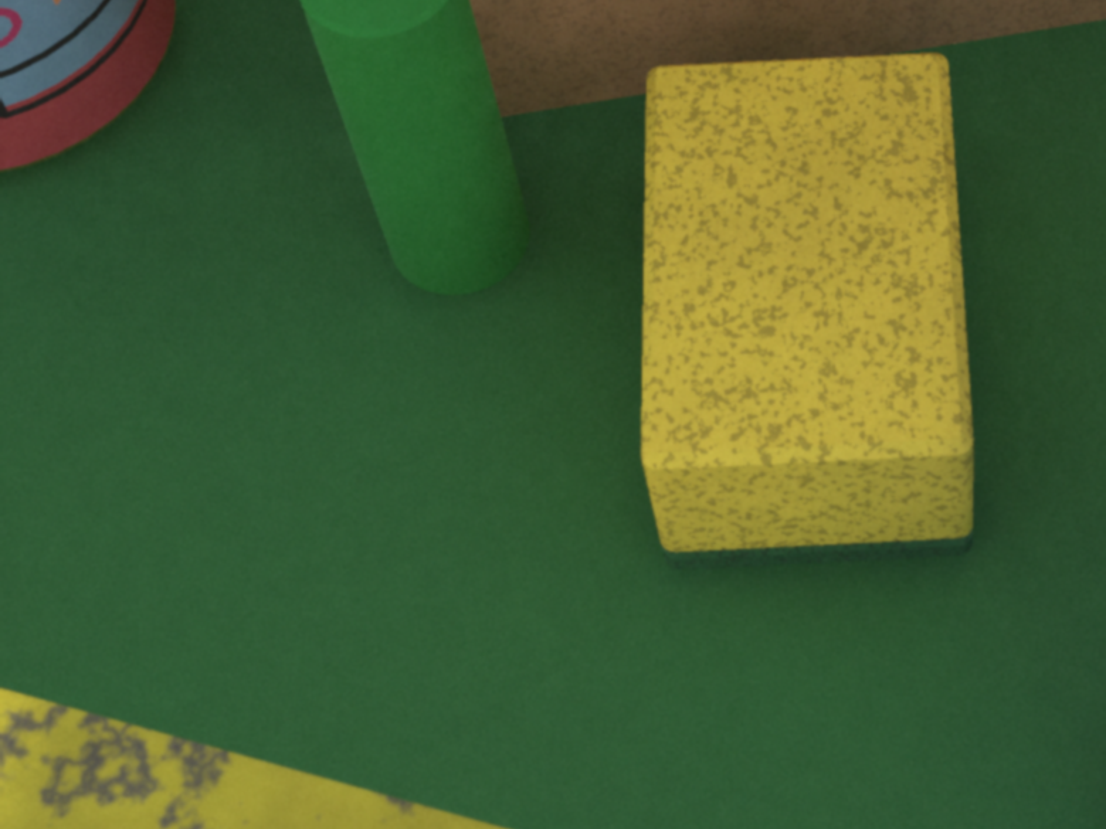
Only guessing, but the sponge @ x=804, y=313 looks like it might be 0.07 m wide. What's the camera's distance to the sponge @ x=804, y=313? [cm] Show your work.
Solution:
Physical span ≈ 5.6 cm
Edges: (644, 318), (963, 303)
Span in the image = √((963 - 644)² + (318 - 303)²) = 319 px
Focal length ≈ 2450 px
Depth = focal length · physical span / span in the image = 2450 · 5.6 / 319 = 43.0 cm
